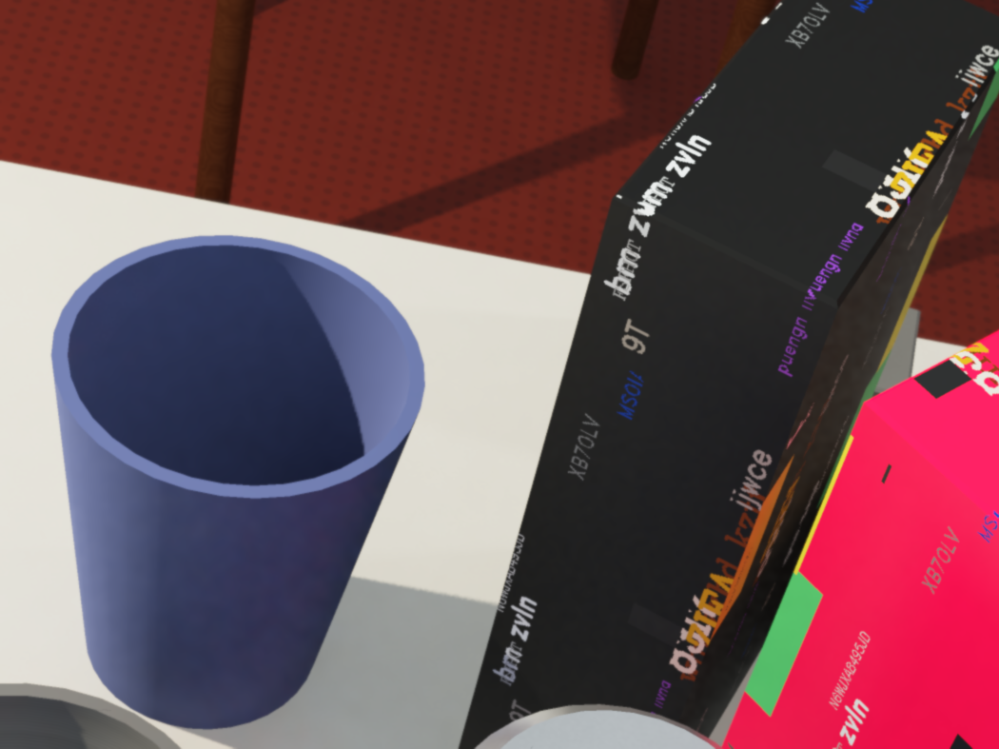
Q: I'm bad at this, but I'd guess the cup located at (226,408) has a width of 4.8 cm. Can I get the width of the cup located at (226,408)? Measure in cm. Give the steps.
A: Depth ~ 43.4 cm
Edges: (69, 499), (398, 459)
Apparent size = sqrt((398 - 69)**2 + (499 - 459)**2) = 331 px
Focal length ~ 2280 px
Physical size = depth * apparent size / focal length = 43.4 * 331 / 2280 = 6.3 cm
